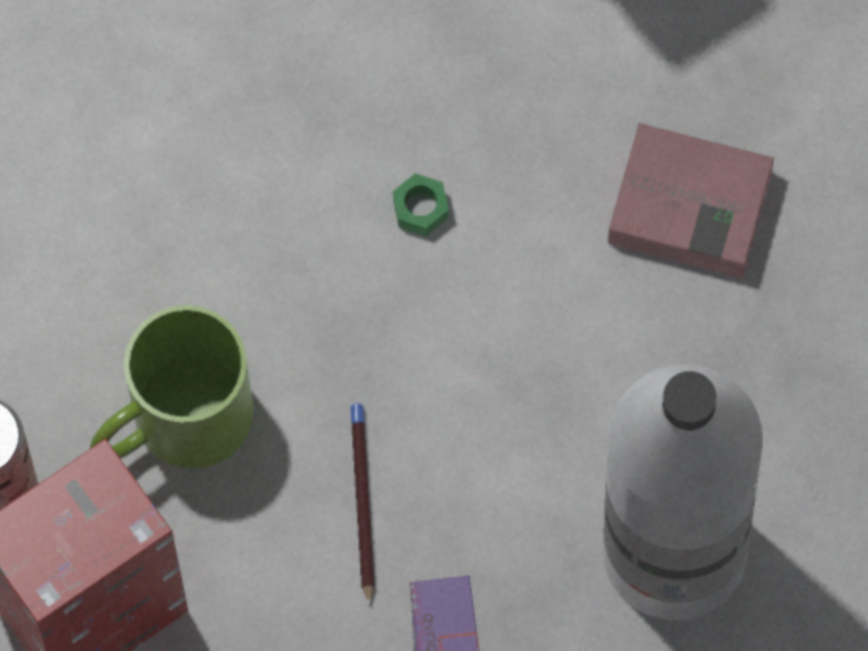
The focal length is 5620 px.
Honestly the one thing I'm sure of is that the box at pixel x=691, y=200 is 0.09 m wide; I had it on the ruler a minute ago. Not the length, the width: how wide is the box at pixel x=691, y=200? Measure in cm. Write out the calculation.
True size ~ 9.0 cm (given)
There's nothing to calculate: the width is 9.0 cm.
